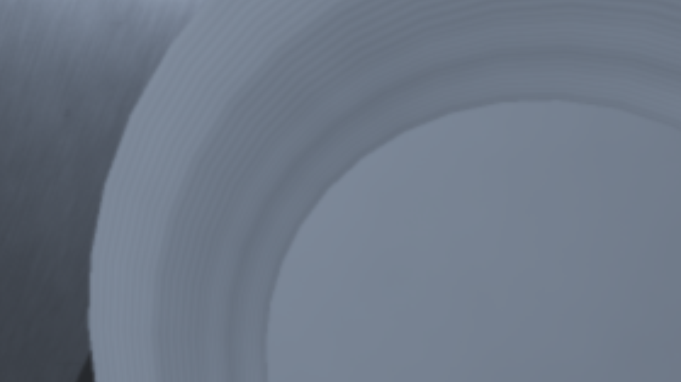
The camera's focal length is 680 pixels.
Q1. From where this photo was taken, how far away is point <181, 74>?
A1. Its depth is about 178 millimetres.

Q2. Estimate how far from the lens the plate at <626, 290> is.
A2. 158 millimetres or so.

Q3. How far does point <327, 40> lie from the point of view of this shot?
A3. Roughly 168 millimetres from the viewpoint.

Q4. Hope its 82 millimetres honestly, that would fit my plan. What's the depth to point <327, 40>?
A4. 168 millimetres, roughly.

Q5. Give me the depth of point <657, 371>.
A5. The camera is 158 millimetres from point <657, 371>.

